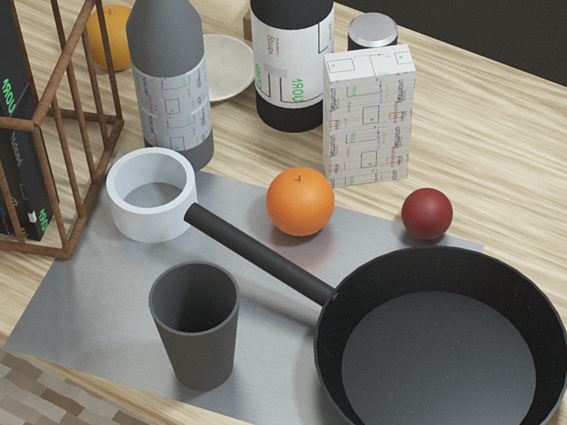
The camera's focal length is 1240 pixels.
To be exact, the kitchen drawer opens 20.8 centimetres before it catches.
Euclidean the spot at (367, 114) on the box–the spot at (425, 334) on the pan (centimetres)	23.1
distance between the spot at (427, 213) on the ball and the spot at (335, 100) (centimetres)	14.8
